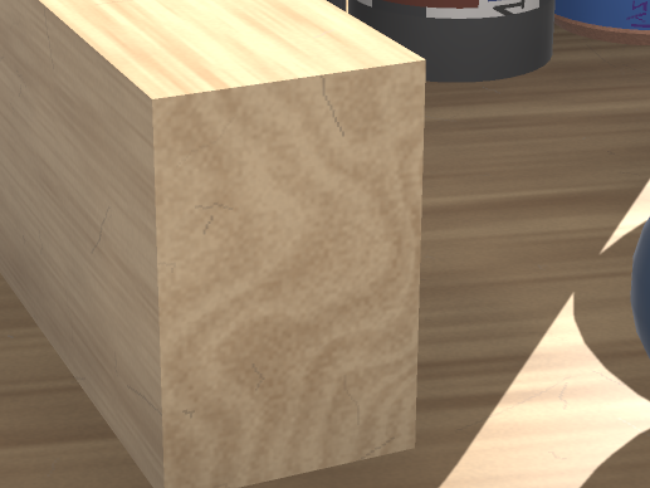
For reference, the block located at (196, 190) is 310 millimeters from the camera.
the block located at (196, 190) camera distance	310 millimeters
